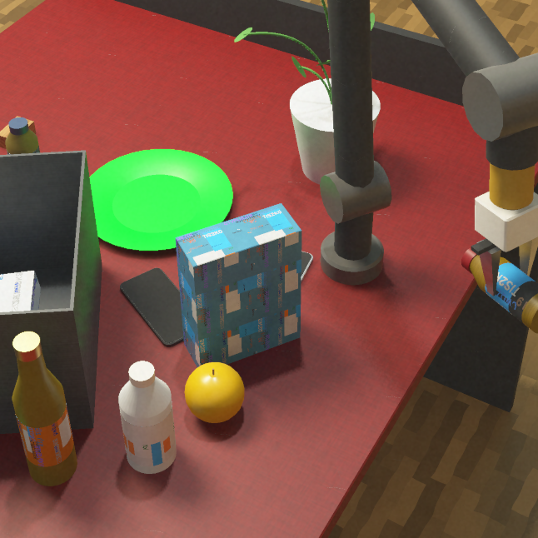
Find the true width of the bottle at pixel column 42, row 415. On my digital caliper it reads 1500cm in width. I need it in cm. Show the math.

1500cm can't be right, so I'll go by the picture.
Distance: about 129.1 cm
Opposite edges: (15, 413), (66, 403)
Apparent size = sqrt((66 - 15)^2 + (413 - 403)^2) = 52 px
Focal length: about 1110 px
Physical size = distance * apparent size / focal length = 129.1 * 52 / 1110 = 6.0 cm
